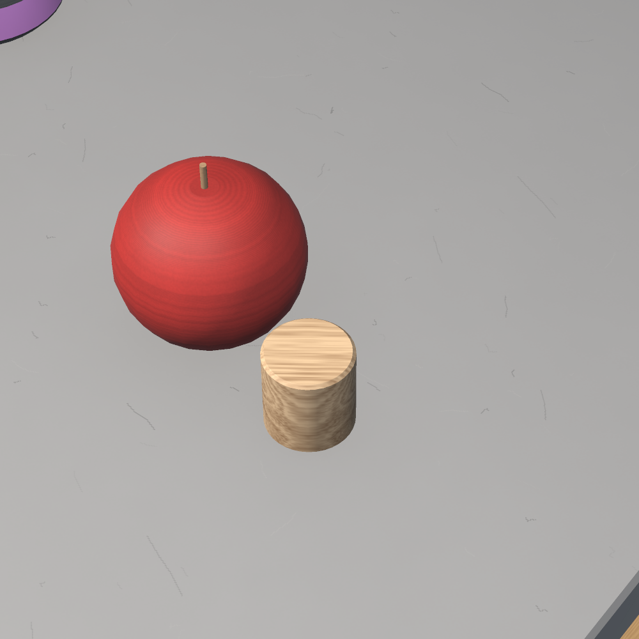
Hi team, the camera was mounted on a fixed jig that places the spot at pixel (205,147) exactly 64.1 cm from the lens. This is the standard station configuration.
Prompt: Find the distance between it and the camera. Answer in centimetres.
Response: 64.1

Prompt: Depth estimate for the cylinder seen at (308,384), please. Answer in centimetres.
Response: 52.4

